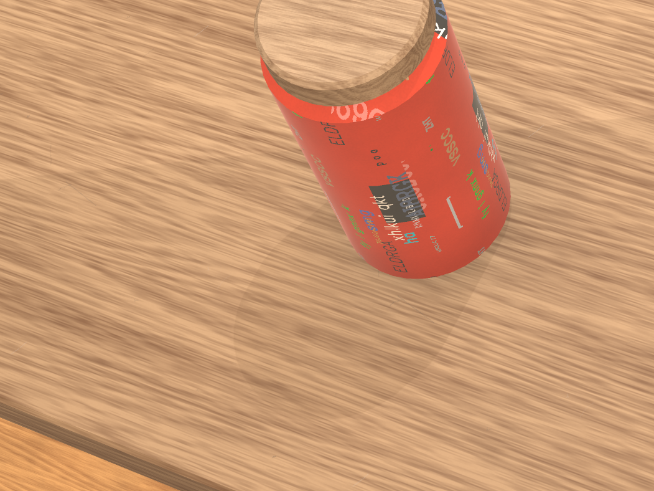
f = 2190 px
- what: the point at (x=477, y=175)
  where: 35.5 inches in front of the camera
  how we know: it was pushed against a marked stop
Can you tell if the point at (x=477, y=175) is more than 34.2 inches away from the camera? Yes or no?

yes

